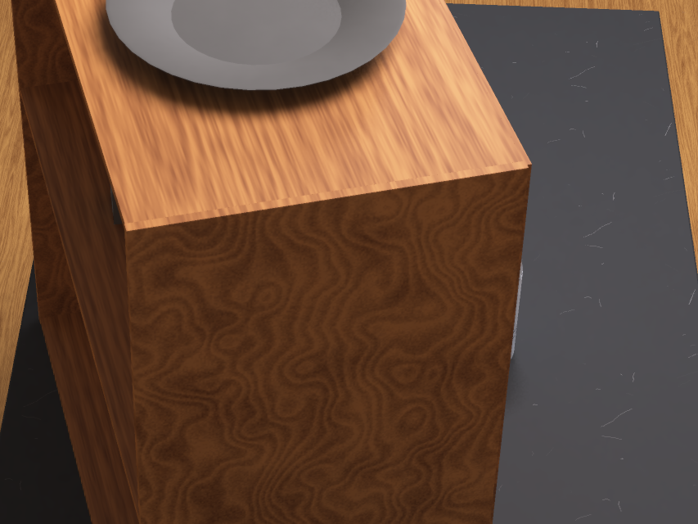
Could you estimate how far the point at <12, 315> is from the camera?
Approximately 2.99 m

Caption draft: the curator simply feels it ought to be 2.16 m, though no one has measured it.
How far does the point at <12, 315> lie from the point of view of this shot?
Approximately 2.99 m

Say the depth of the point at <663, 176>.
Approximately 2.27 m

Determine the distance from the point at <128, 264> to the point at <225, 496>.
Approximately 0.24 m

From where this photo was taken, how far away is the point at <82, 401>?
Approximately 1.99 m

